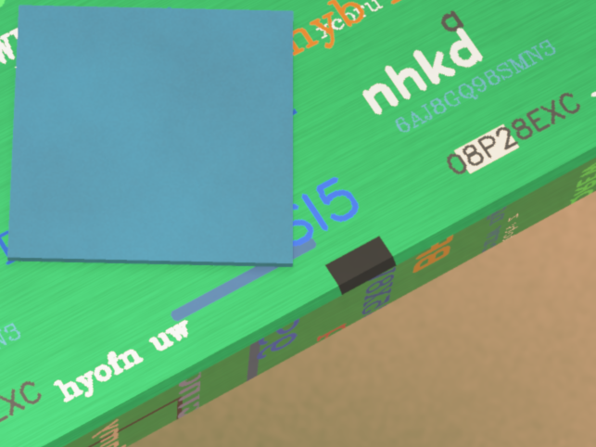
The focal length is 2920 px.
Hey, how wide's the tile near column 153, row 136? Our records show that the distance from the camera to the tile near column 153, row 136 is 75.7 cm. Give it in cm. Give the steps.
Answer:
Depth = 75.7 cm, as given
Edge pixels: (13, 133), (292, 139)
Apparent size = sqrt((292 - 13)^2 + (139 - 133)^2) = 279 px
True size = depth * apparent size / focal length = 75.7 * 279 / 2920 = 7.2 cm
